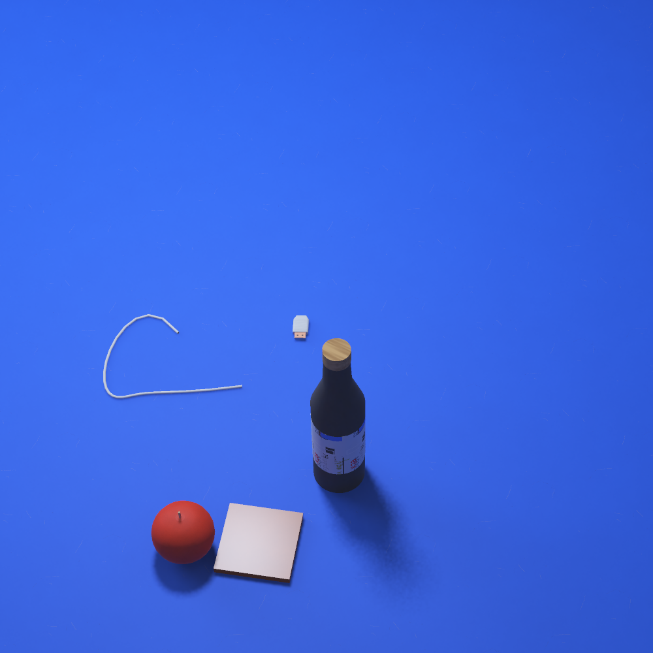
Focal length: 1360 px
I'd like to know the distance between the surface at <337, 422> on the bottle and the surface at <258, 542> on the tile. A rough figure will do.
0.2 m
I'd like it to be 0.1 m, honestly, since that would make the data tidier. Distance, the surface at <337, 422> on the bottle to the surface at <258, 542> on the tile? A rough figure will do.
0.2 m
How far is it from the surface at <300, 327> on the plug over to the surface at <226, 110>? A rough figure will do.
0.4 m
